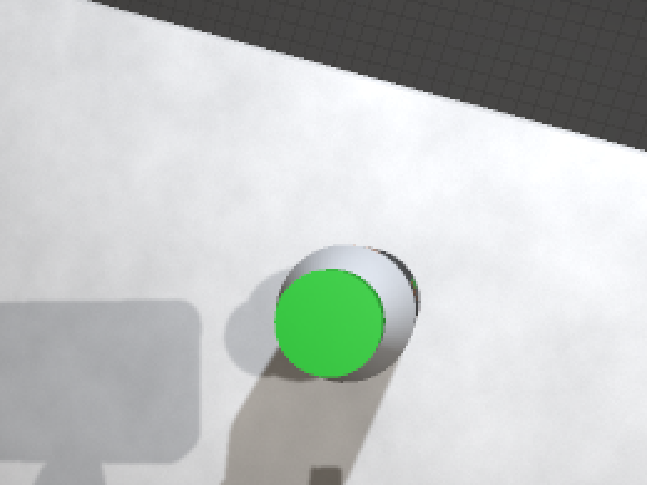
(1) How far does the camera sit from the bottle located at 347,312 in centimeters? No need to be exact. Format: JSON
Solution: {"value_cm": 23}
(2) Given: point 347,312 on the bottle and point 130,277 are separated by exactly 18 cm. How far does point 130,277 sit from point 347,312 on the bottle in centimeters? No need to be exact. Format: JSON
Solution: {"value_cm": 18}
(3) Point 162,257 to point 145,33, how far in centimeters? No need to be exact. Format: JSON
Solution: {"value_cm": 10}
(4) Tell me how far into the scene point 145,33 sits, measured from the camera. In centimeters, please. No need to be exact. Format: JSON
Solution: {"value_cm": 38}
